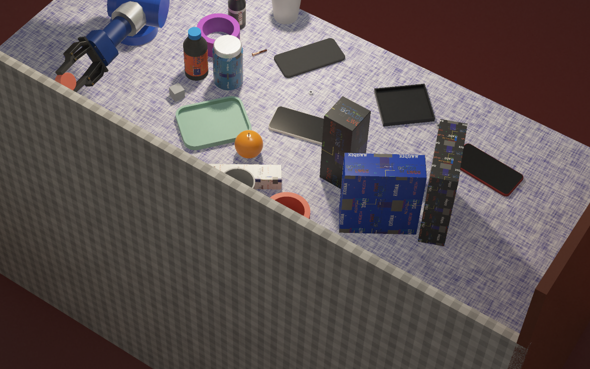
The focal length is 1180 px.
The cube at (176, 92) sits 2.72 m from the camera.
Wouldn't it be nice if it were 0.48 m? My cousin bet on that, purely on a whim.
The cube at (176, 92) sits 2.72 m from the camera.
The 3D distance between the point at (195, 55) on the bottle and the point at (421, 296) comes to 0.94 m.
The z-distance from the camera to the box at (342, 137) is 2.46 m.
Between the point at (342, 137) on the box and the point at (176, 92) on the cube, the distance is 0.47 m.
